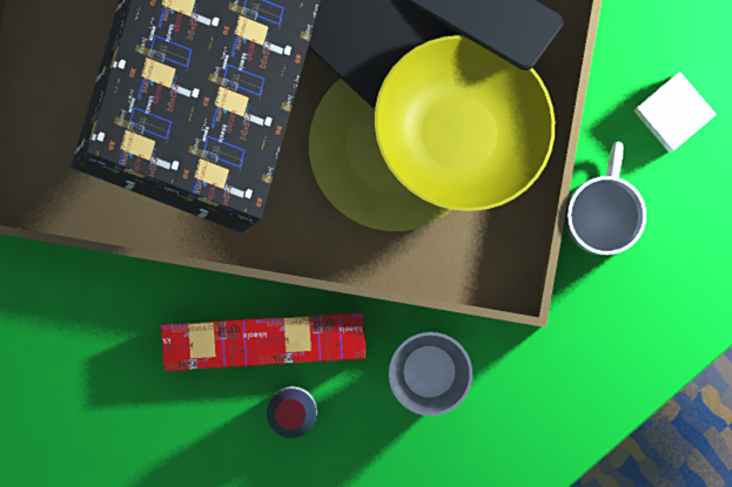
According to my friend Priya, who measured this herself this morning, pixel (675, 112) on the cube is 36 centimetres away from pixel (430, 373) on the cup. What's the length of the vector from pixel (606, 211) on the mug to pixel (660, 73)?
~15 centimetres
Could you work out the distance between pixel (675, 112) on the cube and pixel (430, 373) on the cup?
36 centimetres
